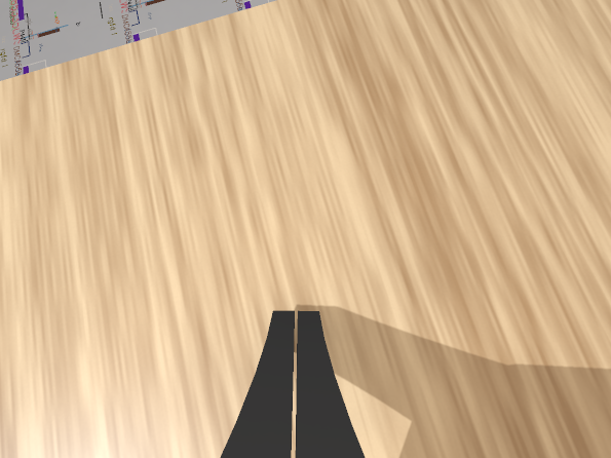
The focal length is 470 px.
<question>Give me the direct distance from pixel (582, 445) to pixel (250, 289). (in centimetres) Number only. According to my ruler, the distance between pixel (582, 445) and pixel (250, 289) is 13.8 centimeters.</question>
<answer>13.8</answer>
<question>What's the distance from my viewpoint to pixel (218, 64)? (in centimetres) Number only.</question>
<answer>24</answer>
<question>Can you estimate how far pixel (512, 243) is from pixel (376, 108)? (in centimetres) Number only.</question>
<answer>8.7</answer>
